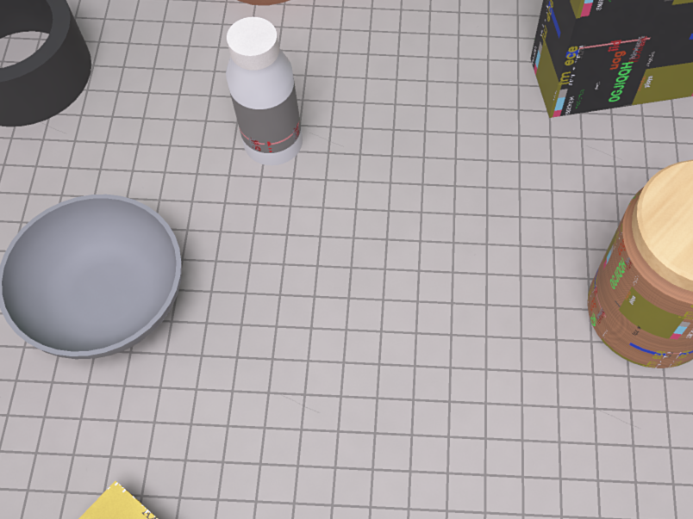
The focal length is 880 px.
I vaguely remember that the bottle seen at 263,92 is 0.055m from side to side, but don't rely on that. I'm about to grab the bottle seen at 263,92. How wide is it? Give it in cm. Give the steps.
Distance from the camera ≈ 55.7 cm
Endpoints: (232, 98), (294, 84)
Span in the image = √((294 − 232)² + (98 − 84)²) = 64 px
Physical span = distance from the camera × span in the image ÷ focal length = 55.7 × 64 ÷ 880 = 4.1 cm
